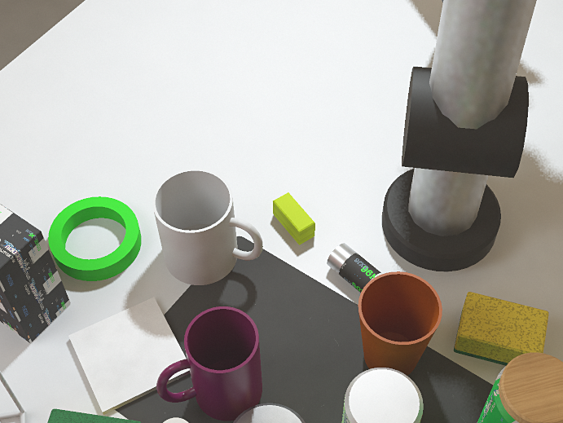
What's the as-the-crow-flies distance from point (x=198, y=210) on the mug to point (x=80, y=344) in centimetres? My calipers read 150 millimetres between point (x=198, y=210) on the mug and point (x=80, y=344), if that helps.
15 cm
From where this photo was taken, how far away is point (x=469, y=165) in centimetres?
64.8 cm
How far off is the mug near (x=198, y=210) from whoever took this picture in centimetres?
76 cm
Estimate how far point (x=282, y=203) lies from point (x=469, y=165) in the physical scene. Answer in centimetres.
18.4 cm
